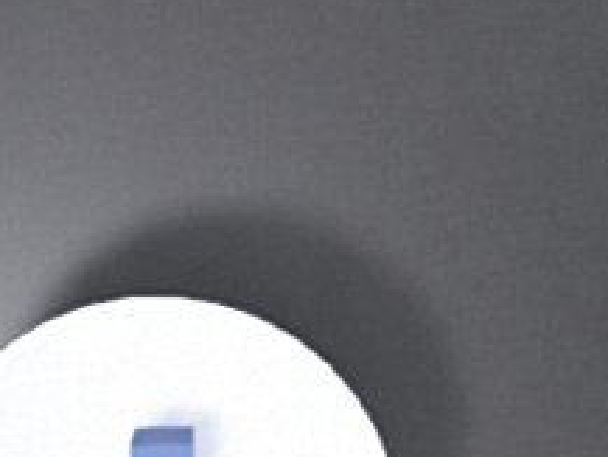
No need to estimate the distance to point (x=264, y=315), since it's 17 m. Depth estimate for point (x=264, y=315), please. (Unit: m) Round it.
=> It looks closer to 0.46 m, so I'd double-check that 17 m.
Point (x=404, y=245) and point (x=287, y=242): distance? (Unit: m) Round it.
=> around 0.05 m
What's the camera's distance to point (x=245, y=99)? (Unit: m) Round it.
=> around 0.45 m
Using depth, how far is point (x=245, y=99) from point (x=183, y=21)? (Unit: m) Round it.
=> around 0.04 m
